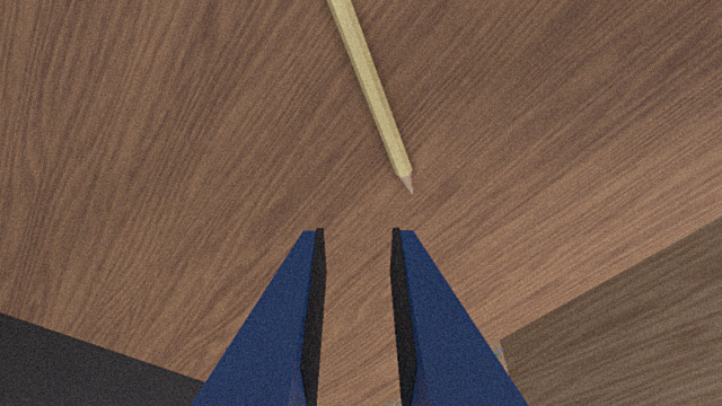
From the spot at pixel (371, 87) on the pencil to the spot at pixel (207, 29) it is 6.8 cm.
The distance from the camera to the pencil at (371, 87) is 16.3 cm.
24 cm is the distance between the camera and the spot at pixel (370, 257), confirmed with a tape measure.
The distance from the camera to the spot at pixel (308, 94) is 17.6 cm.
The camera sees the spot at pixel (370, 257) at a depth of 24 cm.
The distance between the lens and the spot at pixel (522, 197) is 20.8 cm.
